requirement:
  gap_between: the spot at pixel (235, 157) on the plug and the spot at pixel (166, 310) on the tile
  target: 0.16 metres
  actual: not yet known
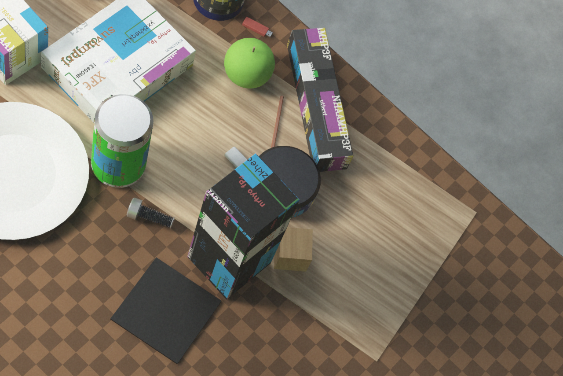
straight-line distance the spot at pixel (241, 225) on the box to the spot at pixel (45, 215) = 0.28 metres
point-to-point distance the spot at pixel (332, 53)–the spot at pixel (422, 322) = 0.38 metres
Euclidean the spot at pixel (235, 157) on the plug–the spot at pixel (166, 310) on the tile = 0.21 metres
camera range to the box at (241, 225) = 1.34 metres
